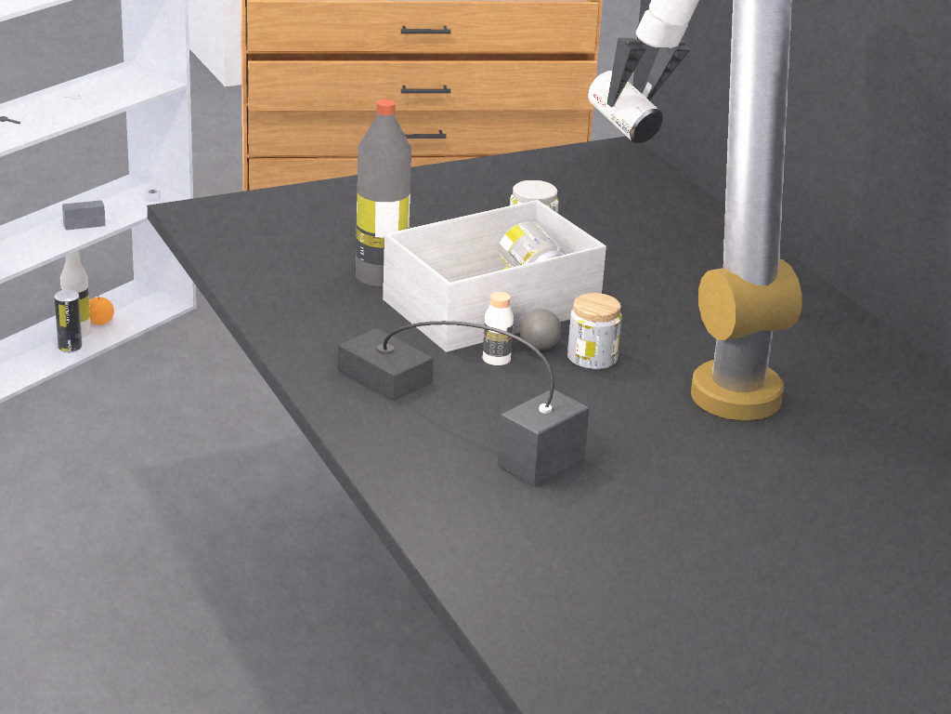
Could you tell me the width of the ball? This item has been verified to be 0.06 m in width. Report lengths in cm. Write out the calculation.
Real size ≈ 6.0 cm, as given
So the width is 6.0 cm.
